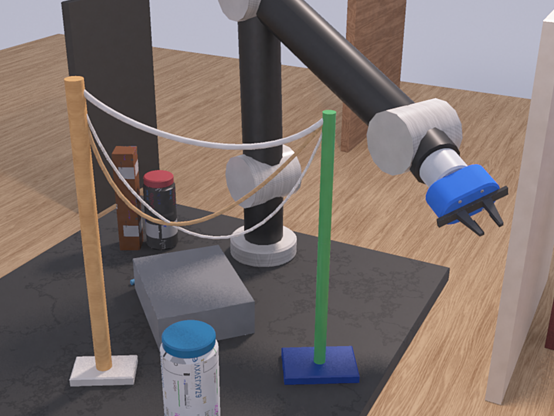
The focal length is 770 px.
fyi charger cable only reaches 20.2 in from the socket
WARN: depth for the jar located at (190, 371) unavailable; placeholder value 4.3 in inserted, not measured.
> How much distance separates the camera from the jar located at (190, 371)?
around 38.5 in
